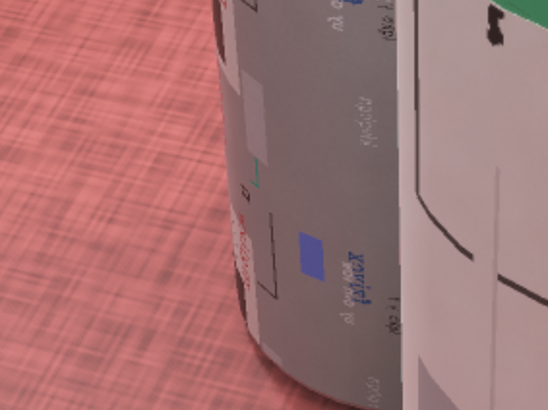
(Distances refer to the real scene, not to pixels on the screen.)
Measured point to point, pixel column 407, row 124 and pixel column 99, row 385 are 5.7 inches apart.
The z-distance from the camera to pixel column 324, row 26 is 14.6 inches.
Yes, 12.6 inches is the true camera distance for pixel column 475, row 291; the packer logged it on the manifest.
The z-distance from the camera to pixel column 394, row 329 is 16.4 inches.
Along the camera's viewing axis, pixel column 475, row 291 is 12.6 inches out.
